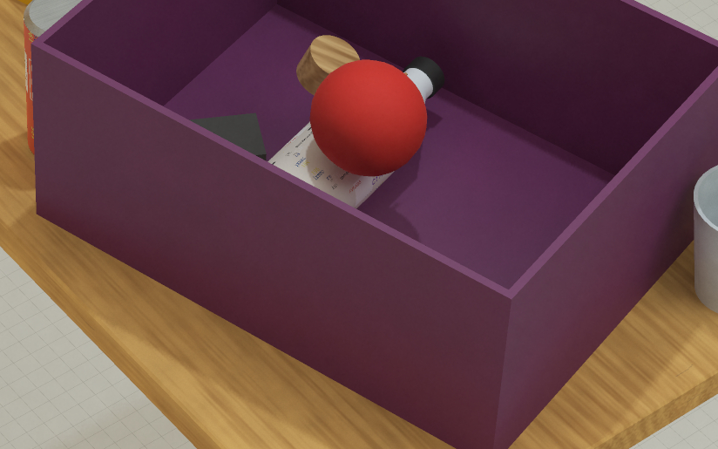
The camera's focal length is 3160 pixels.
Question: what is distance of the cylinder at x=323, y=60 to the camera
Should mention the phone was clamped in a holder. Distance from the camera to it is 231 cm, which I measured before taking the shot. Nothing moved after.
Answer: 231 cm

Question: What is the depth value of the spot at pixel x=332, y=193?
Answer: approximately 227 cm

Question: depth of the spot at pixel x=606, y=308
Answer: approximately 224 cm

